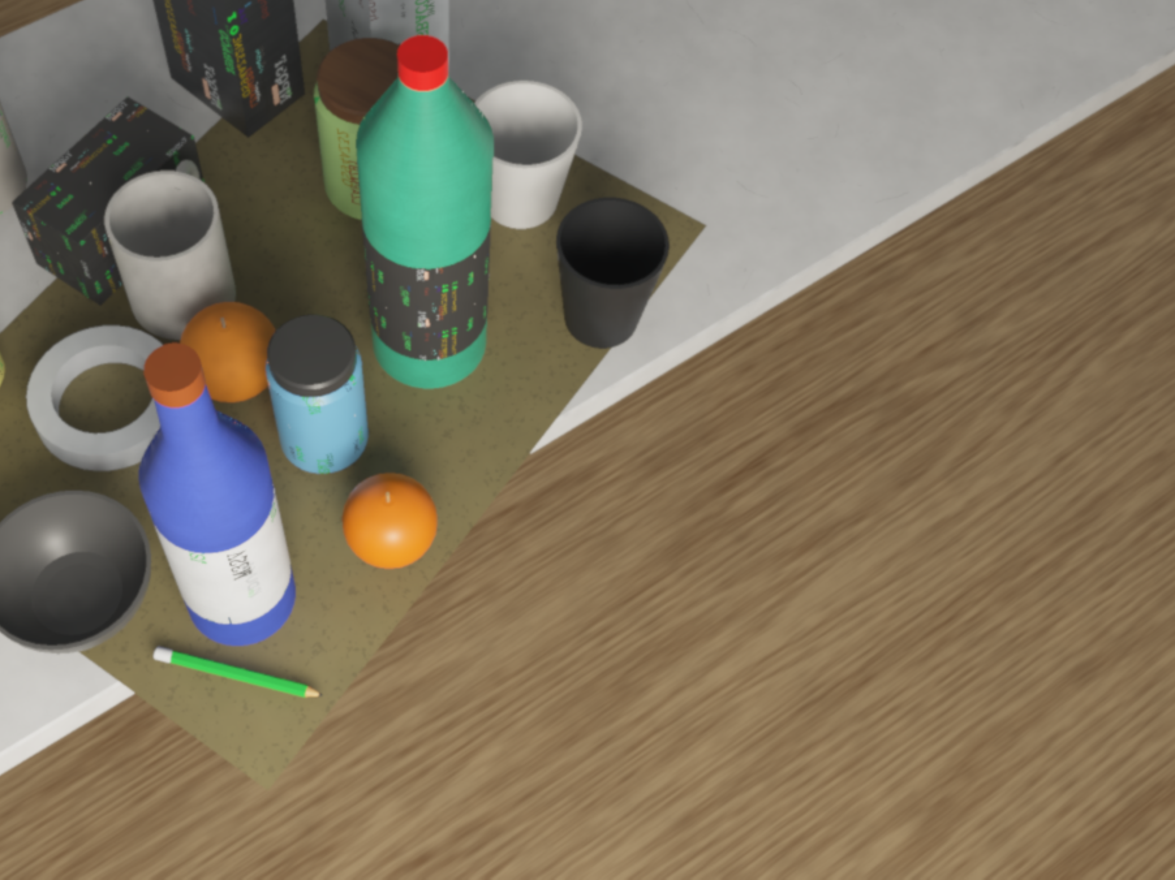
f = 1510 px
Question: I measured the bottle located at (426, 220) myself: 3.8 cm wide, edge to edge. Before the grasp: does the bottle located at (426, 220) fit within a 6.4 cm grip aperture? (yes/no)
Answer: yes

